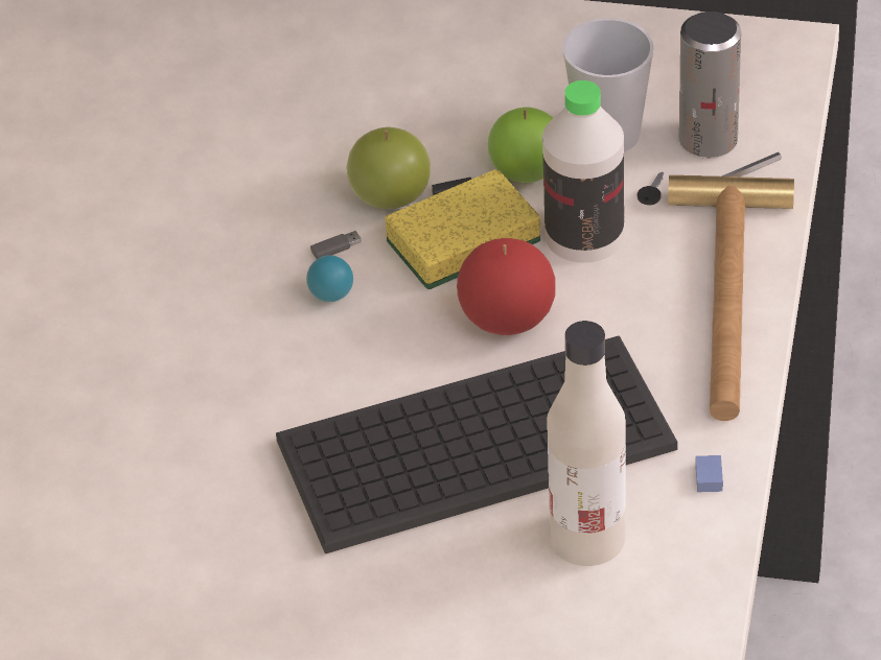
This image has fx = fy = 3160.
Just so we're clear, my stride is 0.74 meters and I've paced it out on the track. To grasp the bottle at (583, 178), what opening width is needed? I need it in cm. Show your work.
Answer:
Depth ≈ 267.8 cm
Endpoints: (543, 171), (623, 171)
Size in the image = 623 - 543 = 80 px
Physical size = depth · size in the image / focal length = 267.8 · 80 / 3160 = 6.8 cm
